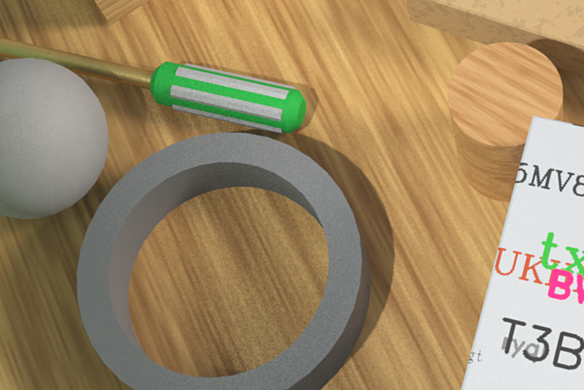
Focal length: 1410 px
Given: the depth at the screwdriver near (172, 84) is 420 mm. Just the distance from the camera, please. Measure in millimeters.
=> 420 mm
